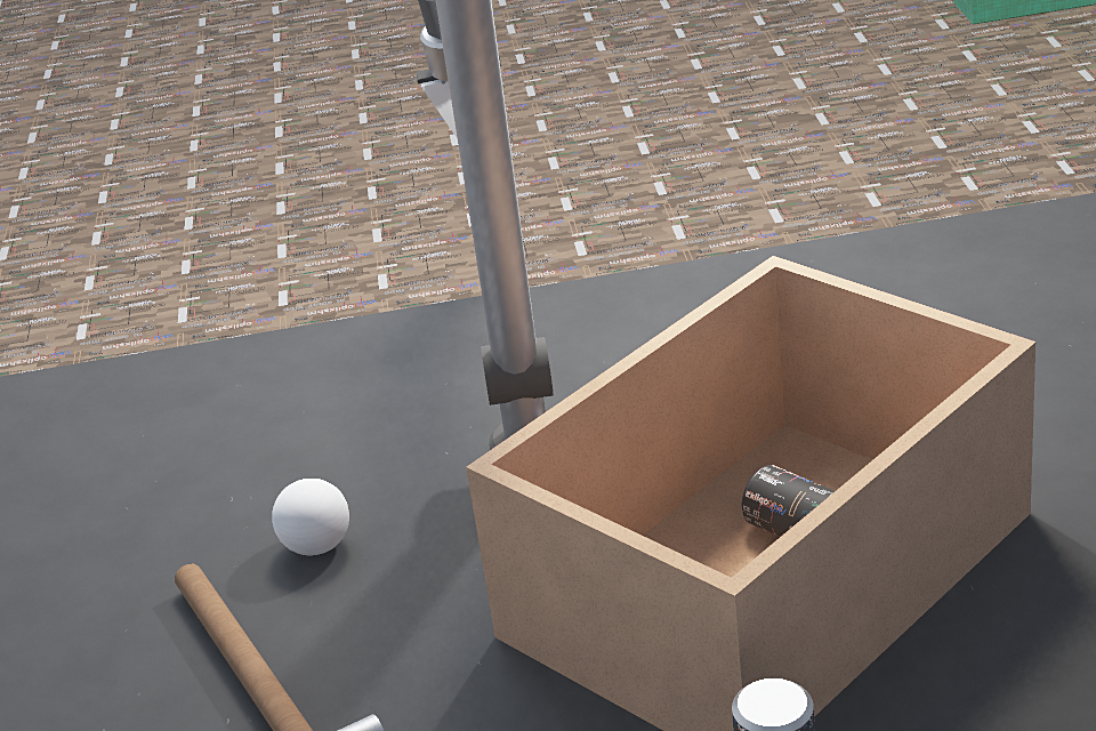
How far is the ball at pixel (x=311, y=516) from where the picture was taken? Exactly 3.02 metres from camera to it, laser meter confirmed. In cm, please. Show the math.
Distance ≈ 302.0 cm (as stated)
Answer: 302.0 cm
